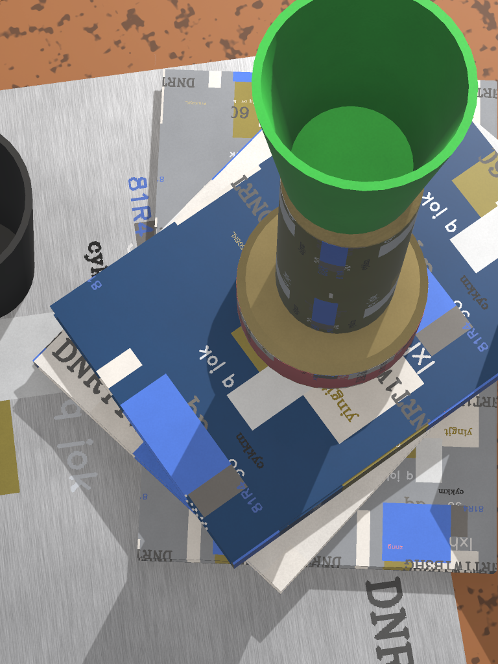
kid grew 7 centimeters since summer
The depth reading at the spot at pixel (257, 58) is 55.7 centimeters.
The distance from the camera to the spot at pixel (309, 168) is 54.8 centimeters.
